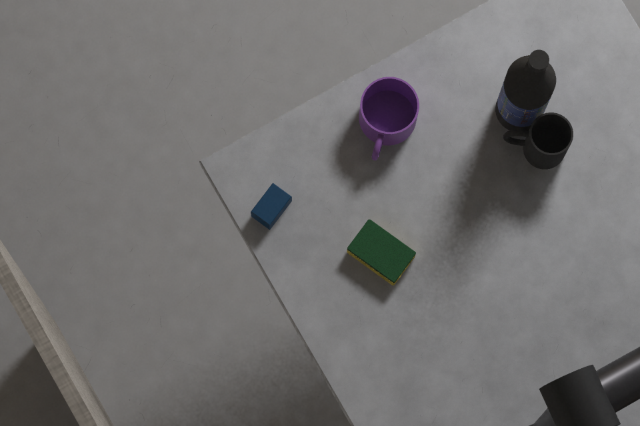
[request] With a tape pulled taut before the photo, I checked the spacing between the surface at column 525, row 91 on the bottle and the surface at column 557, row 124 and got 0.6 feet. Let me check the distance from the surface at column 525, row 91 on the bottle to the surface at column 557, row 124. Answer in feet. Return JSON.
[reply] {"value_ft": 0.6}
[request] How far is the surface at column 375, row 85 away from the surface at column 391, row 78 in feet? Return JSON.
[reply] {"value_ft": 0.1}
